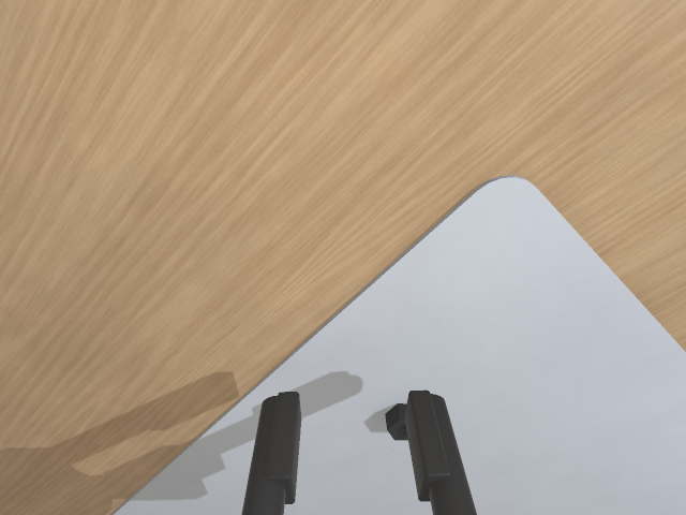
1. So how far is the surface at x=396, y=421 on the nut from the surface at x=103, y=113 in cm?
About 15.8 cm.
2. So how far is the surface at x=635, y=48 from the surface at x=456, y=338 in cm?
About 10.6 cm.
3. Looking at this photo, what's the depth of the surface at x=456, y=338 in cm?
About 14.8 cm.
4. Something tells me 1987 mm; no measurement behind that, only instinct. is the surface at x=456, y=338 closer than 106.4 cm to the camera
Yes.
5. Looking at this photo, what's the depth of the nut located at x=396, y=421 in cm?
About 16.5 cm.
